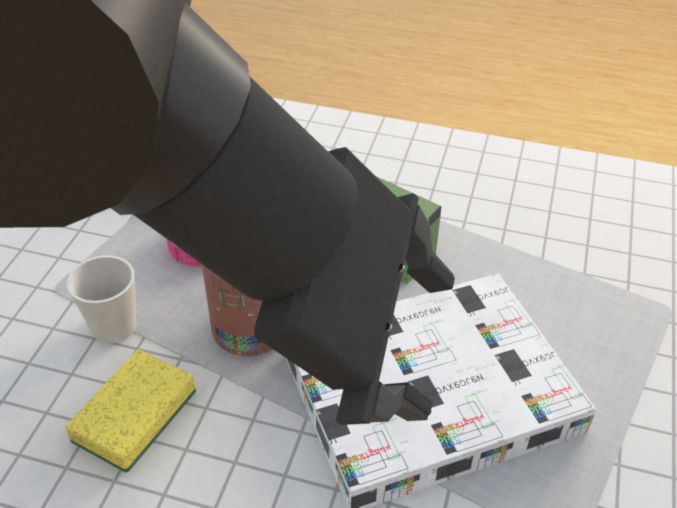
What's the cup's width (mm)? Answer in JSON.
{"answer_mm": 64}
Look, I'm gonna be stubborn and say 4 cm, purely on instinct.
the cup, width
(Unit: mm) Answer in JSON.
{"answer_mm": 64}
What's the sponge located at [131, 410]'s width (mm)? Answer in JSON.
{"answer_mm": 78}
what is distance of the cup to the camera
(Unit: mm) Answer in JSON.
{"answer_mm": 926}
